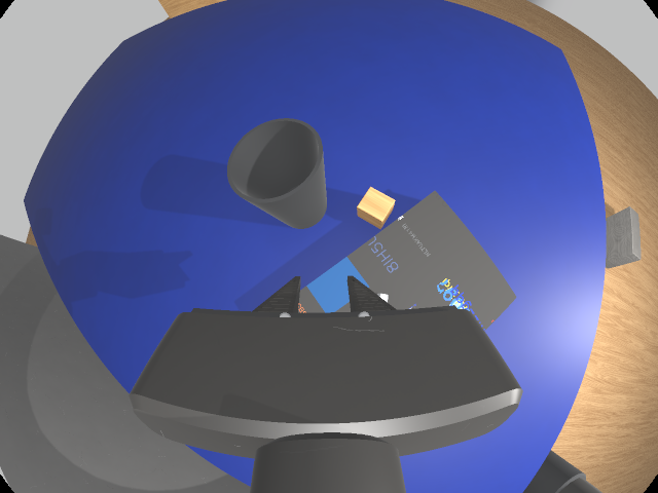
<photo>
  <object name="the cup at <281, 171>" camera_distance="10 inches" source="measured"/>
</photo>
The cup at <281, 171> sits 10 inches from the camera.
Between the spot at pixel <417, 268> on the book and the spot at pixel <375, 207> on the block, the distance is 3 inches.
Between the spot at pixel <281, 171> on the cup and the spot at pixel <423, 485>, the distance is 16 inches.
